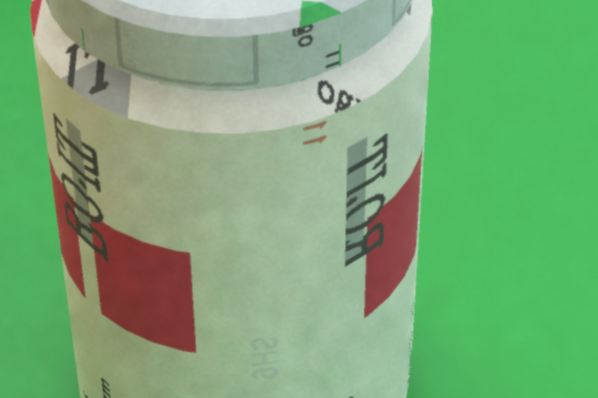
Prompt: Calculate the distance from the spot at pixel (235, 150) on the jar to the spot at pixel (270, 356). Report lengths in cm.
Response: 5.3

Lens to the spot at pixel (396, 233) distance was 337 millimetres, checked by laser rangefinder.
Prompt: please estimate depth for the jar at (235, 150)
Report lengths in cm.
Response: 30

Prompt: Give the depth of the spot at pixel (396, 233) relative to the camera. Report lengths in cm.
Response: 33.7

